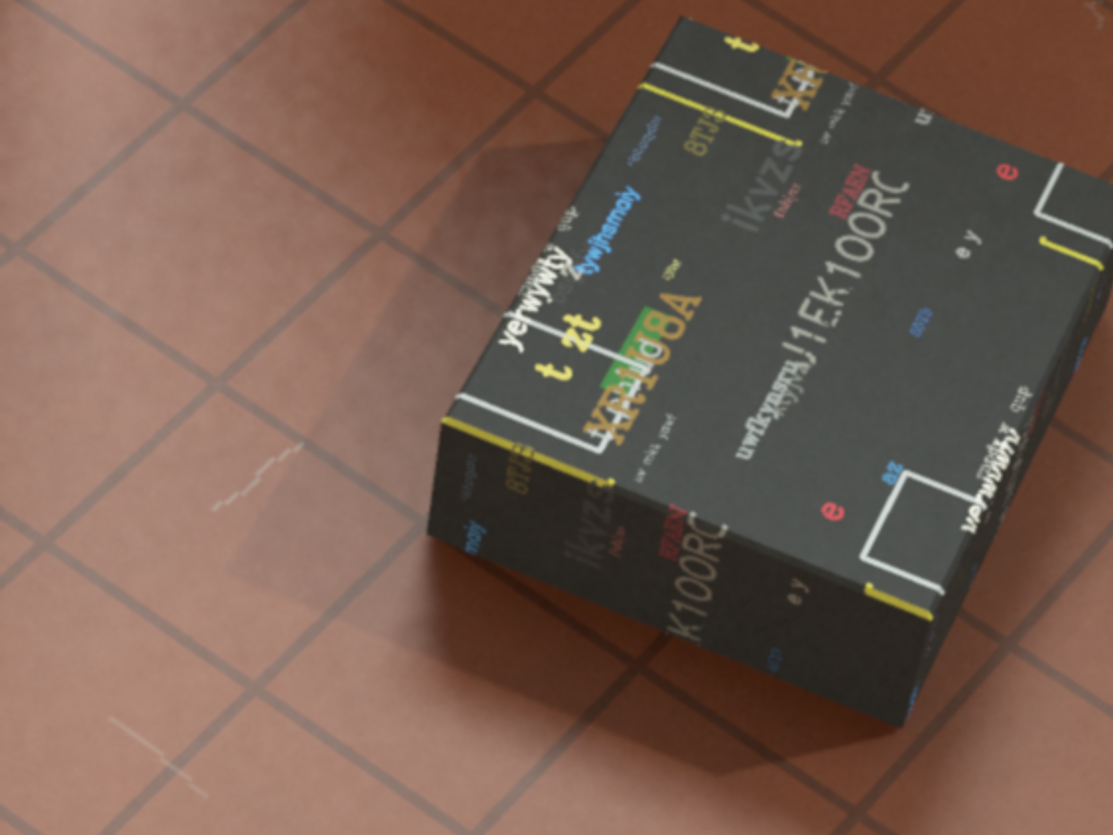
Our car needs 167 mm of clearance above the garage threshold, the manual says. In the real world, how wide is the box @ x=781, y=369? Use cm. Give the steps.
Depth ≈ 75.2 cm
Edges: (536, 263), (1028, 464)
Size in the image = √((1028 - 536)² + (464 - 263)²) = 531 px
Focal length ≈ 5270 px
Actual size = depth × size in the image / focal length = 75.2 × 531 / 5270 = 7.6 cm
